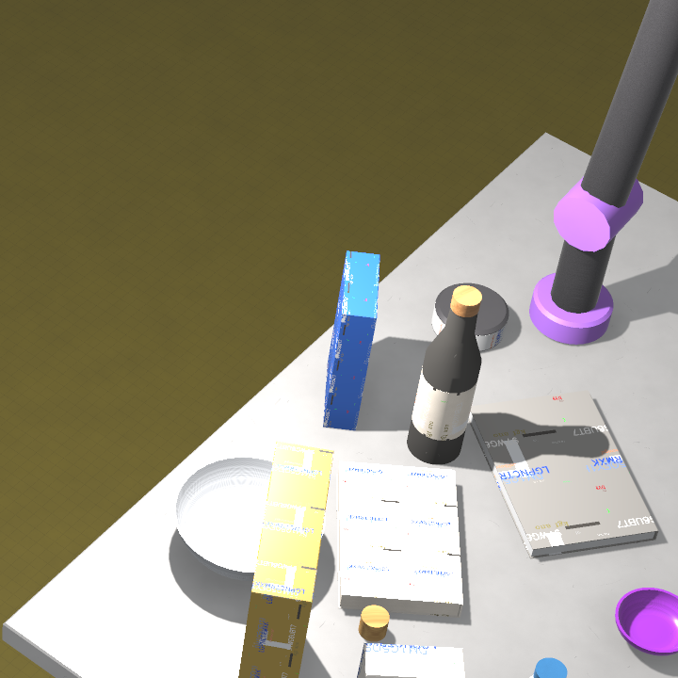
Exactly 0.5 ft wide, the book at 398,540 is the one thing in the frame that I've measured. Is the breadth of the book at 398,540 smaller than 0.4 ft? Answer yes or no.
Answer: No
